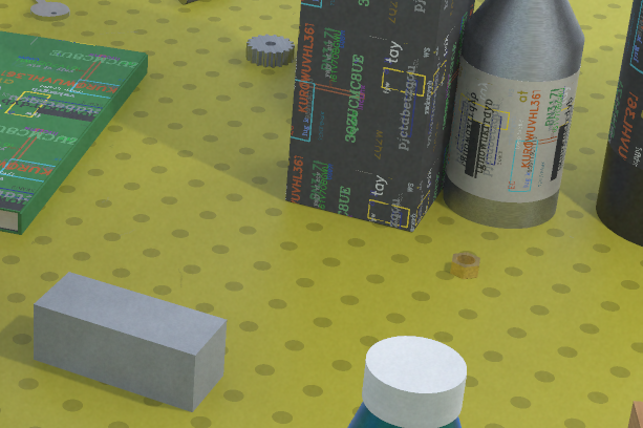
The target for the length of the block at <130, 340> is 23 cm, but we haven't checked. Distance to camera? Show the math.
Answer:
True size: about 8.4 cm
Edges: (33, 312), (223, 370)
Size in the image = sqrt((223 - 33)^2 + (370 - 312)^2) = 199 px
Focal length: about 1590 px
Distance = focal length * true size / size in the image = 1590 * 8.4 / 199 = 67.1 cm
